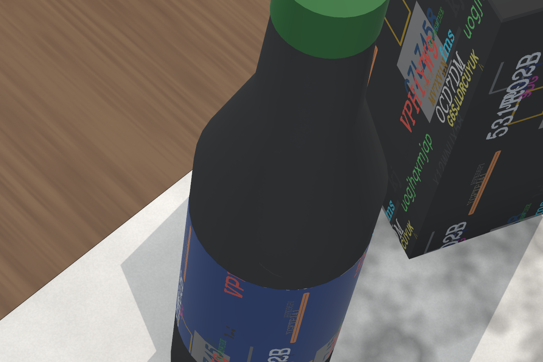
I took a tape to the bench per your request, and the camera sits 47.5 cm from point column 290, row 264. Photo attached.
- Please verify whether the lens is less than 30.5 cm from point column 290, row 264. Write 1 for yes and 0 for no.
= 0
